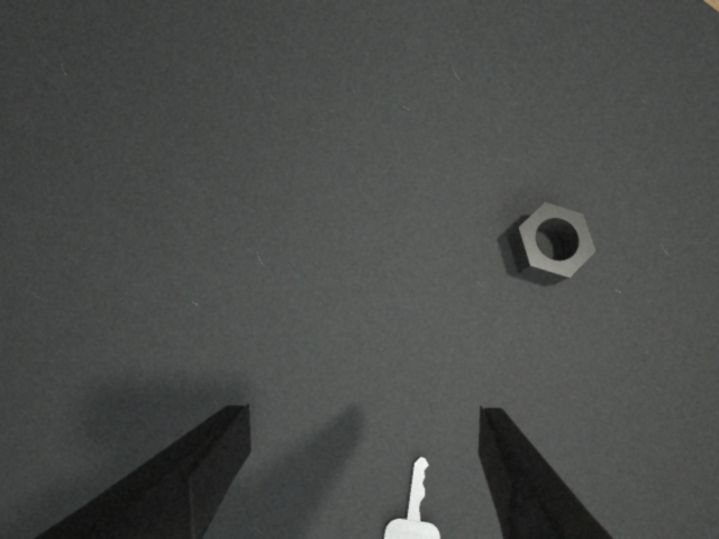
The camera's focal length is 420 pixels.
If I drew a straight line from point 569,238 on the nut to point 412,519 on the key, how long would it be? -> That's roughly 17.2 centimetres.
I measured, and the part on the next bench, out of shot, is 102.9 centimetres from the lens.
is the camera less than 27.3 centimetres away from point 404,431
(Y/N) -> Y.
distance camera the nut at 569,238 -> 23.2 centimetres from the camera.
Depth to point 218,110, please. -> 26.8 centimetres, roughly.
